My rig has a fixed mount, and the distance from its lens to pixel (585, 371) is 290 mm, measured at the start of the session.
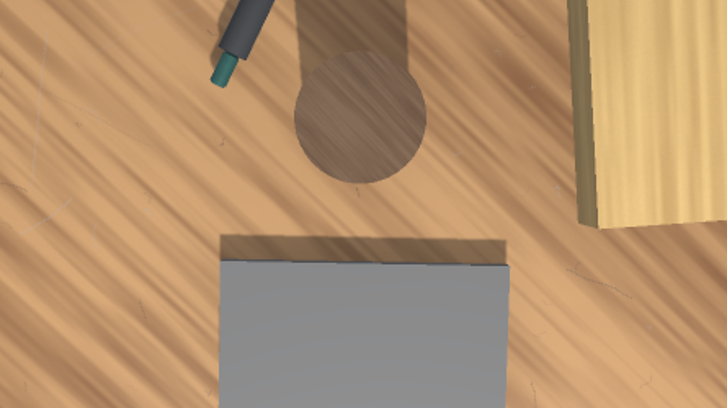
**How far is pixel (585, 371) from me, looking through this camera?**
It's 290 mm away.

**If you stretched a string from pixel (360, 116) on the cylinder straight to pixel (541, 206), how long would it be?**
Straight line: 88 mm.

